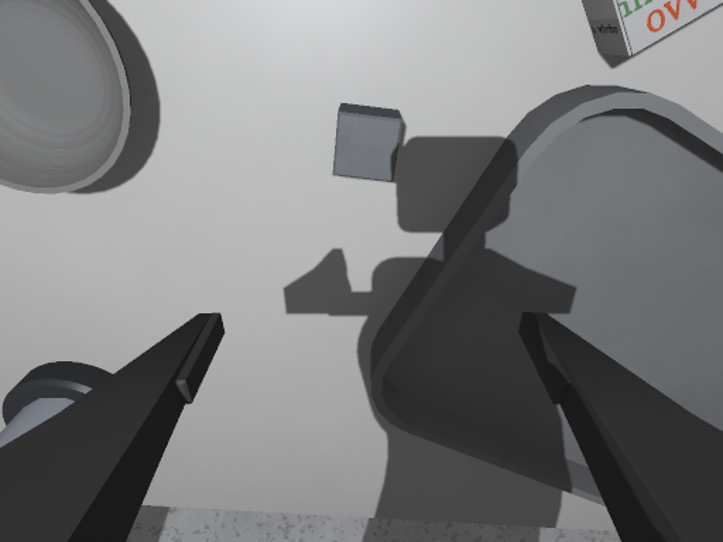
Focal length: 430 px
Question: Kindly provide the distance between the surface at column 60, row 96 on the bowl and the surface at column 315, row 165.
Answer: 12.5 centimetres

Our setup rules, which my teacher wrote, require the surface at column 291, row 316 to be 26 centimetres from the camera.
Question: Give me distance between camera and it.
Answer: 27.1 centimetres

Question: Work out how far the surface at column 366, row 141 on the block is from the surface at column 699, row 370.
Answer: 27.2 centimetres

